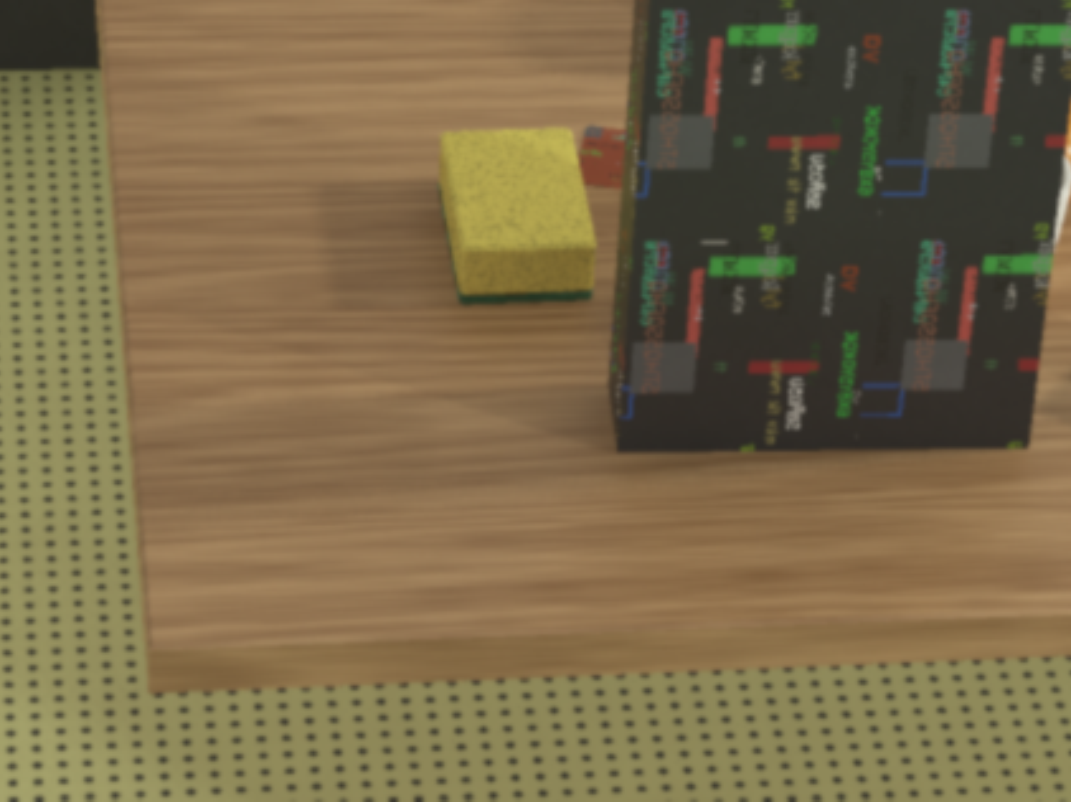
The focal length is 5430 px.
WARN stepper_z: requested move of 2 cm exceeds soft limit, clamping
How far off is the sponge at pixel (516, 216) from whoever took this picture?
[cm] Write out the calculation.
Real size ≈ 7.3 cm
Endpoints: (446, 219), (588, 213)
Size in pixels = √((588 - 446)² + (219 - 213)²) = 142 px
Depth = focal length × real size / size in pixels = 5430 × 7.3 / 142 = 279.1 cm
